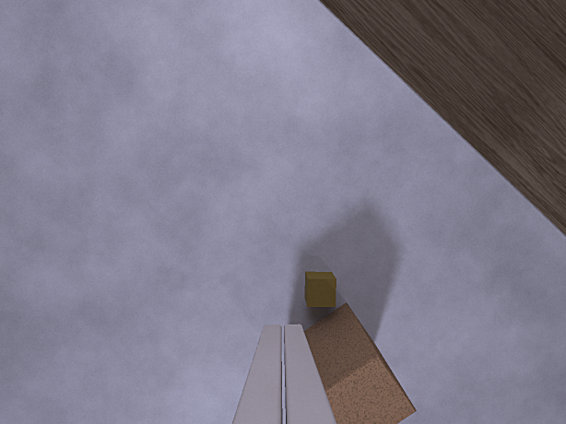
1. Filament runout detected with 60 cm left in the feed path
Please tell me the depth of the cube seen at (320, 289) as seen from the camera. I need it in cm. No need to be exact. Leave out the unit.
29
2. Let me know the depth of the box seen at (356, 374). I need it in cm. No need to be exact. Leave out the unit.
22
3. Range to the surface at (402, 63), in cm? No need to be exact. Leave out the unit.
112
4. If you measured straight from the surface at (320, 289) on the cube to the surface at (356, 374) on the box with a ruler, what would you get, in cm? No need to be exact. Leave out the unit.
8
